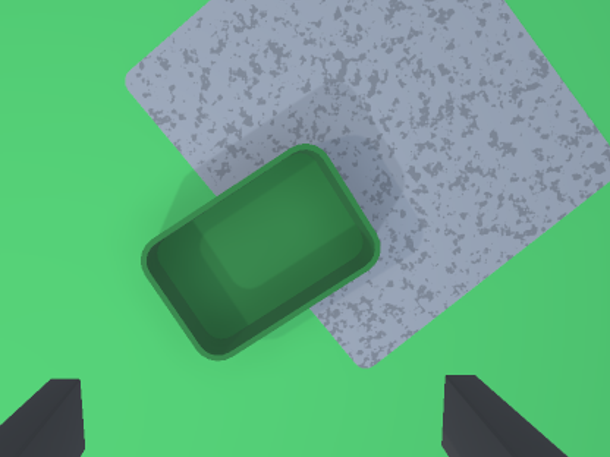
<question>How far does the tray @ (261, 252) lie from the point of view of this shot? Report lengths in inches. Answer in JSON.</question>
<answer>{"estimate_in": 16.6}</answer>
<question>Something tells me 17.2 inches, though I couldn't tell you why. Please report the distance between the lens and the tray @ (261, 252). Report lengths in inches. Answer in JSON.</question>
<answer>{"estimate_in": 16.6}</answer>
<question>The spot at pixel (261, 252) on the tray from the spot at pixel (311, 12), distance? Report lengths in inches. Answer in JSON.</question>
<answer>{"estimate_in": 7.1}</answer>
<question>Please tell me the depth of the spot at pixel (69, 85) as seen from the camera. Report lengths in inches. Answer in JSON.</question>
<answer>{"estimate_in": 15.8}</answer>
